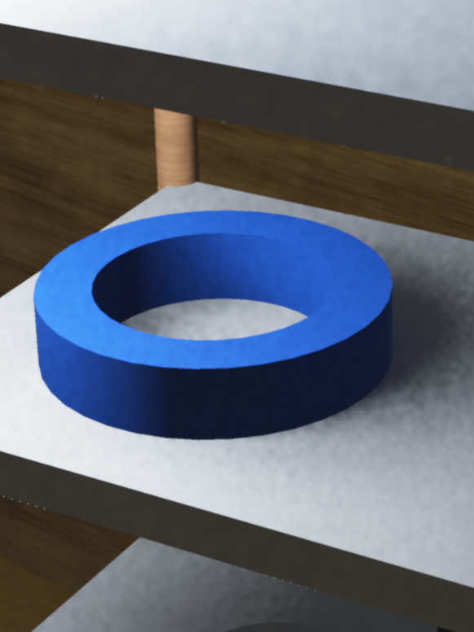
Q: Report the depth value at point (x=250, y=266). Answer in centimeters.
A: 77.8 cm
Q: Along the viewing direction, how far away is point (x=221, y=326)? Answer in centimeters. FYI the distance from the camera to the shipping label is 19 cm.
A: 76.7 cm
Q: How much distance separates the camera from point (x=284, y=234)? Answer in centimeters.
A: 77.2 cm
